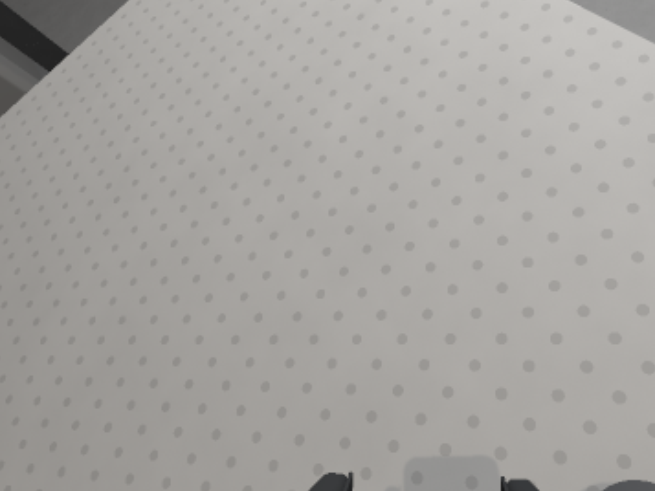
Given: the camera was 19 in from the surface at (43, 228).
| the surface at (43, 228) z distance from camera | 19 in |
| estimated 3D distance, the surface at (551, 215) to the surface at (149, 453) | 11 in |
